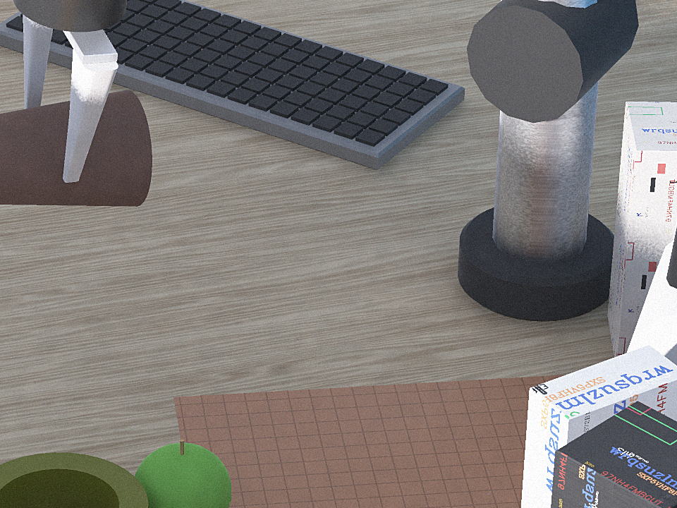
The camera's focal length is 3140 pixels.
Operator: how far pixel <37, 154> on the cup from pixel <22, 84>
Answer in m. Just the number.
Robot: 0.5
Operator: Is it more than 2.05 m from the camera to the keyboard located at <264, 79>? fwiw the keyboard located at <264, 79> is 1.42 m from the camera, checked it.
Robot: No.
